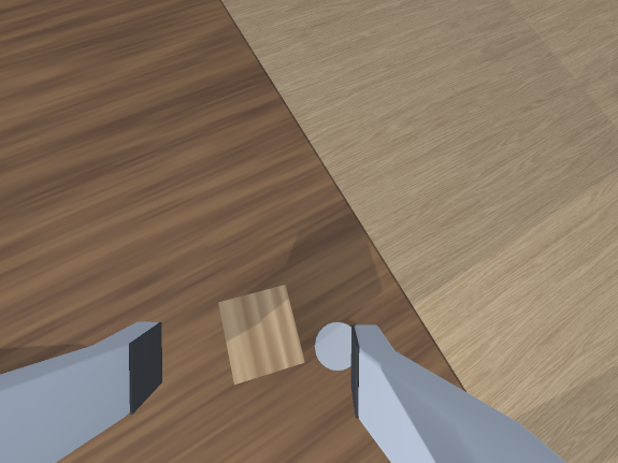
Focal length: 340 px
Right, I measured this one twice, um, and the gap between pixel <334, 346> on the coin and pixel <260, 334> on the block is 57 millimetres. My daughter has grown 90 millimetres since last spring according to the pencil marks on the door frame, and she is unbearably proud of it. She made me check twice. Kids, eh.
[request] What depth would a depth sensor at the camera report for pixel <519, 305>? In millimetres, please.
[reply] 1040 millimetres
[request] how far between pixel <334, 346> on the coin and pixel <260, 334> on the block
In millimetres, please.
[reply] 57 millimetres
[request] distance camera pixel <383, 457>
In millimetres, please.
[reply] 201 millimetres
